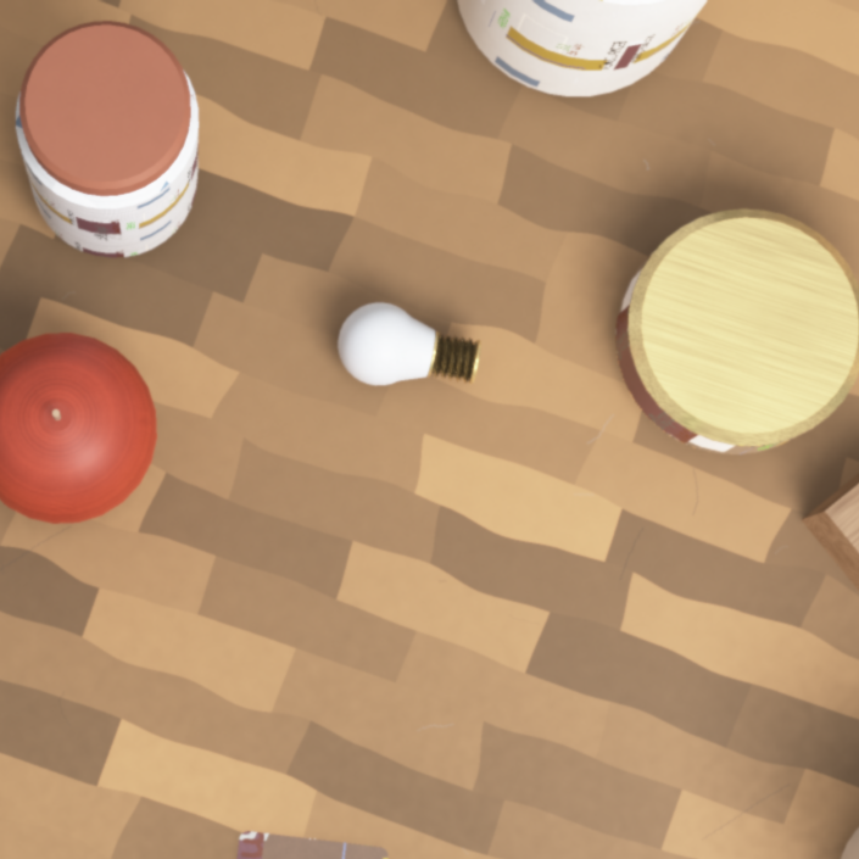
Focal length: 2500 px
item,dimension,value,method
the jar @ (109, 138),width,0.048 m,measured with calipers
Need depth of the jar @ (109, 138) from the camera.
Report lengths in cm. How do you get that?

Physical size = 4.8 cm, as given
Edges: (18, 138), (197, 138)
Size in pixels = 197 − 18 = 179 px
Depth = focal length × physical size ÷ size in pixels = 2500 × 4.8 ÷ 179 = 67.0 cm
